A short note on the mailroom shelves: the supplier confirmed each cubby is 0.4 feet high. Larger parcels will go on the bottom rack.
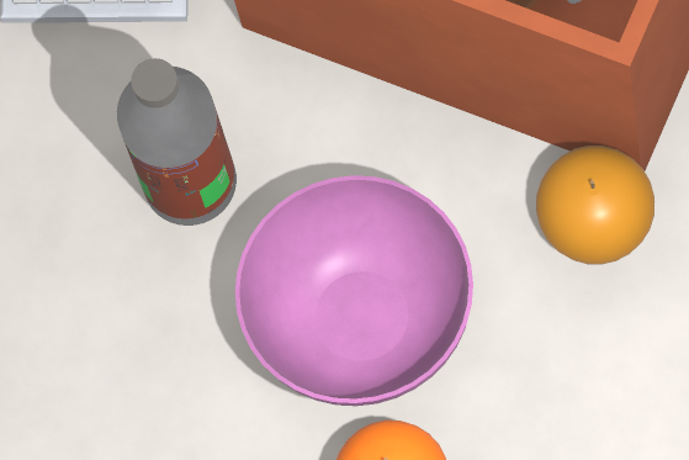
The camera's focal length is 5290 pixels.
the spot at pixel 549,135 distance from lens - 11.8 feet
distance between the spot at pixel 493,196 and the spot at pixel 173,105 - 0.9 feet
